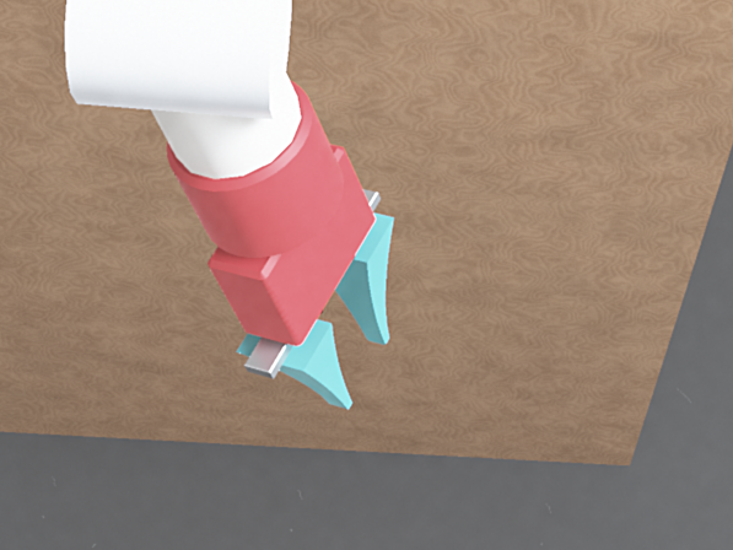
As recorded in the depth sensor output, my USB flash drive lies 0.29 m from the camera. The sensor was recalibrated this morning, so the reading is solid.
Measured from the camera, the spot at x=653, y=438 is 2.11 m away.
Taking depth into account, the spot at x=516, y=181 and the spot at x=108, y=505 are 0.72 m apart.
